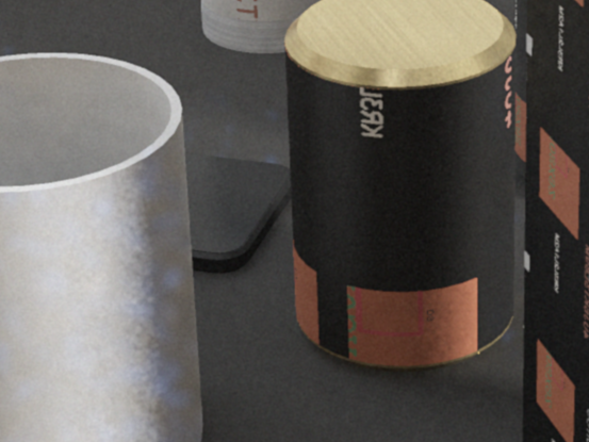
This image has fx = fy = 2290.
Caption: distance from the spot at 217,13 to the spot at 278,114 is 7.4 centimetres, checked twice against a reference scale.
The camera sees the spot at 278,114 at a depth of 91.7 centimetres.
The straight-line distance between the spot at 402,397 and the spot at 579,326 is 12.9 centimetres.
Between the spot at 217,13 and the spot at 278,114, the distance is 7.4 centimetres.
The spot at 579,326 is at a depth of 61.7 centimetres.
